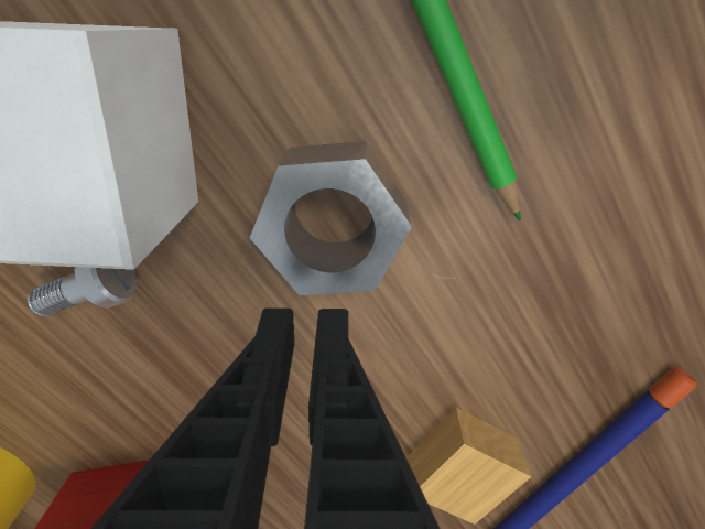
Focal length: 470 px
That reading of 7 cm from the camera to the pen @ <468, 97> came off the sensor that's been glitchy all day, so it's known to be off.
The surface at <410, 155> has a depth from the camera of 14 cm.
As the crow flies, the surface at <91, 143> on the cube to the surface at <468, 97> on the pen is 9 cm.
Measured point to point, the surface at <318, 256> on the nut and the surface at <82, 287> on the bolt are 7 cm apart.
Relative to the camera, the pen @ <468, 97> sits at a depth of 12 cm.
